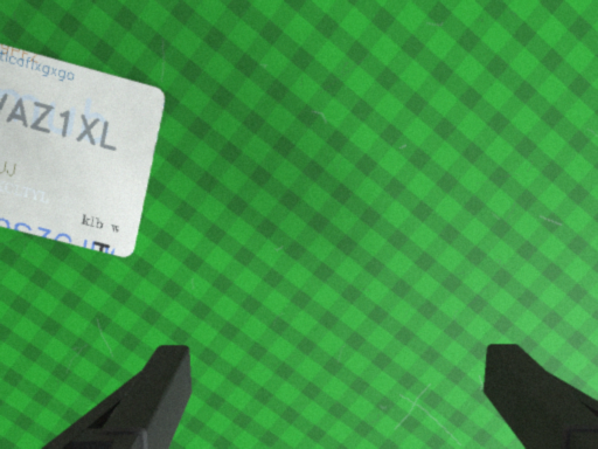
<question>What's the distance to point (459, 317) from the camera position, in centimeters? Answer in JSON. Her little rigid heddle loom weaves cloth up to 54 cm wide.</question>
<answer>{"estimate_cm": 15}</answer>
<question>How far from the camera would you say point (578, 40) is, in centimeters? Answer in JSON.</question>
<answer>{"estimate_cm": 13}</answer>
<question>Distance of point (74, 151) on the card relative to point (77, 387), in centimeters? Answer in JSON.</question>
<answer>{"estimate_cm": 8}</answer>
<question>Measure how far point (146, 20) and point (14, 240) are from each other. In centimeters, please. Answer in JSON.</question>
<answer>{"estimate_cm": 8}</answer>
